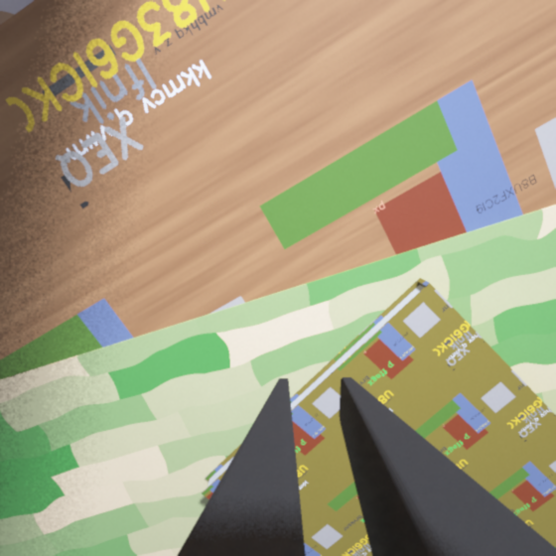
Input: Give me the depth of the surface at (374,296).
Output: Its depth is about 0.152 metres.
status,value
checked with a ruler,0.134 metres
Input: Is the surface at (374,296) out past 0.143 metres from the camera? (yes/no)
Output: no
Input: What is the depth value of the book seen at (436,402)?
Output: 0.136 metres.
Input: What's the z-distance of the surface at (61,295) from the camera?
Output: That's 0.132 metres.
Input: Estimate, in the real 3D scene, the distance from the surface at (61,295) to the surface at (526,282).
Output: I get 0.195 metres.
